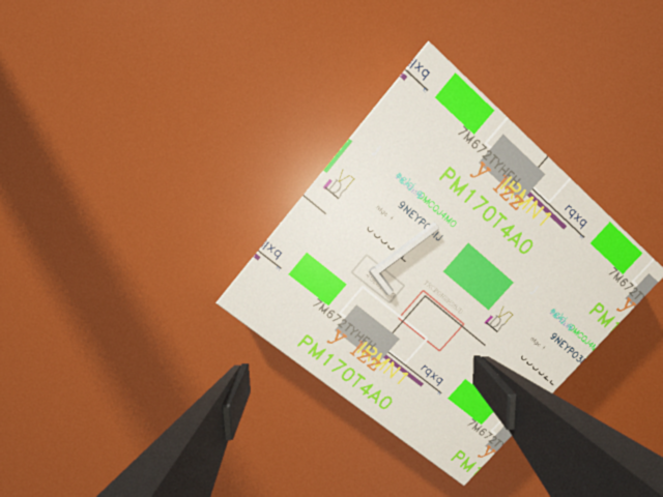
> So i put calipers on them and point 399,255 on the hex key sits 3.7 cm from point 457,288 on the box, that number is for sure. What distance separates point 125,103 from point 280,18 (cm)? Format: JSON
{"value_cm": 9}
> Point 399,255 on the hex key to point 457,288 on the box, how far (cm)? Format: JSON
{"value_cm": 3.7}
